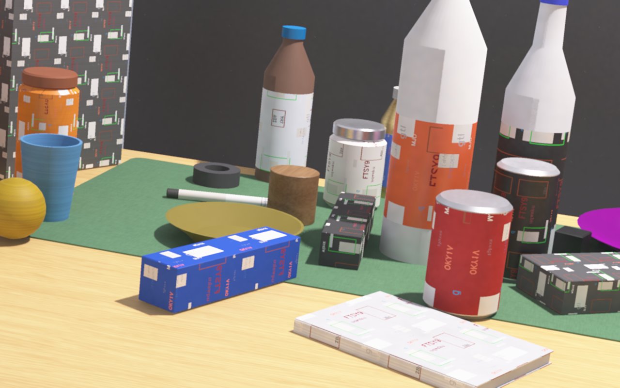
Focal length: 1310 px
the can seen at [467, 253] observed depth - 123 cm
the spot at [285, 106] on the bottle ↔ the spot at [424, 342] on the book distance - 59 cm
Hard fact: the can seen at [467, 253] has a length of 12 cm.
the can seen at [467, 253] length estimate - 12 cm
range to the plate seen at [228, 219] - 142 cm
